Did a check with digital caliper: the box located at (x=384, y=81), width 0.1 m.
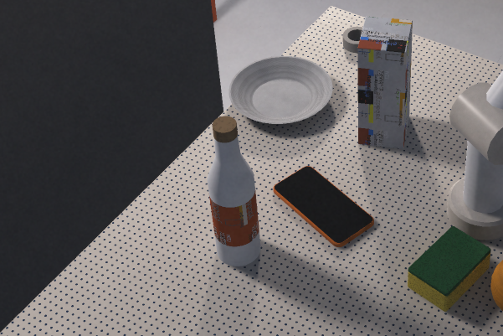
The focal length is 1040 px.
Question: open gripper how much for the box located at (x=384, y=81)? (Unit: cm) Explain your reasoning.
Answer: Physical size ≈ 10.0 cm, as given
So the width is 10.0 cm.
